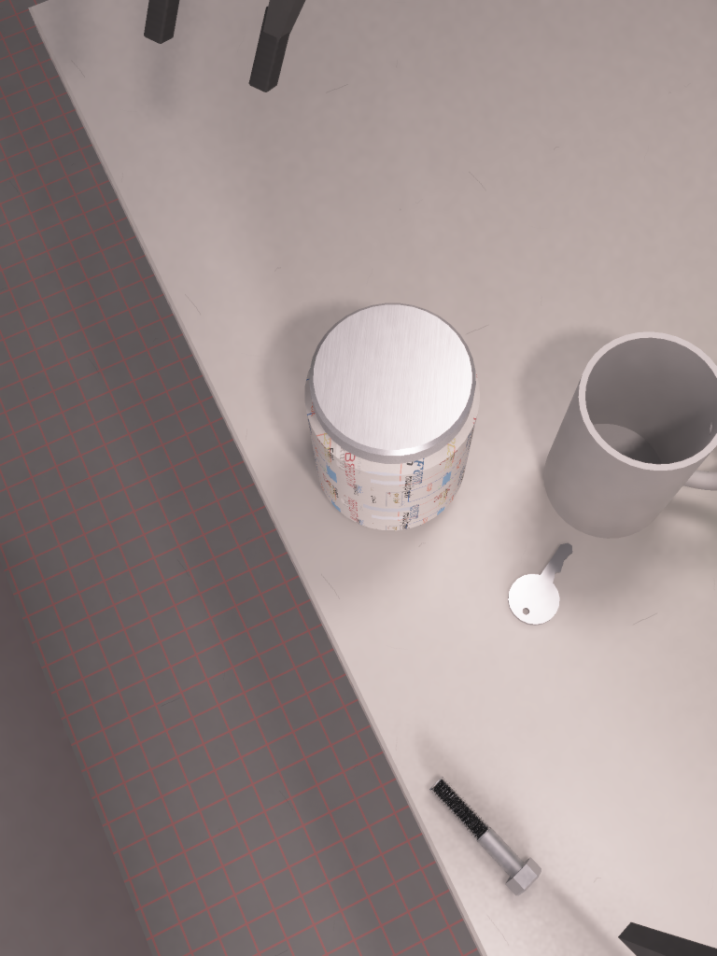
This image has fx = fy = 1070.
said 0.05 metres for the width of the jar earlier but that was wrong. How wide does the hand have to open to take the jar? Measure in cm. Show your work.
Distance ≈ 50.2 cm
Edge pixels: (307, 416), (476, 416)
Apparent span = 476 - 307 = 169 px
Physical span = distance · apparent span / focal length = 50.2 · 169 / 1070 = 7.9 cm
